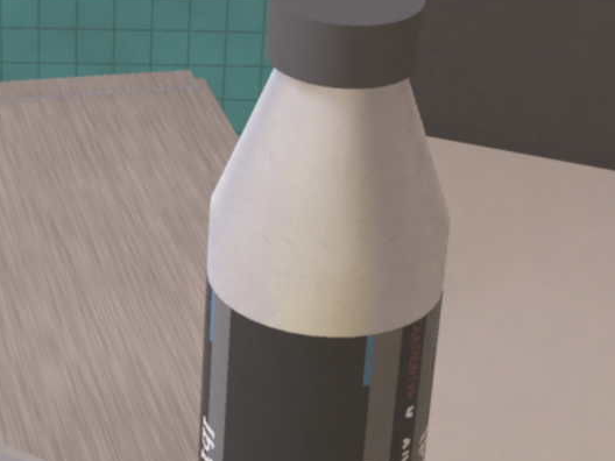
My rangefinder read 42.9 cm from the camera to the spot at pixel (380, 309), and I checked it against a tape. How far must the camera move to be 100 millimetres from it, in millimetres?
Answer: 329 millimetres
